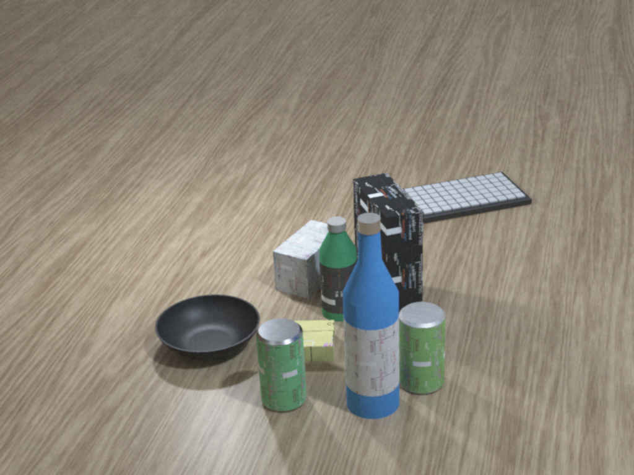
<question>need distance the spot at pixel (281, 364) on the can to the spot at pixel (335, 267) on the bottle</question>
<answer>0.25 metres</answer>
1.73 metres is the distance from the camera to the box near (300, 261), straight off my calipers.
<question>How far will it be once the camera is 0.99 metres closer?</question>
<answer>0.74 metres</answer>
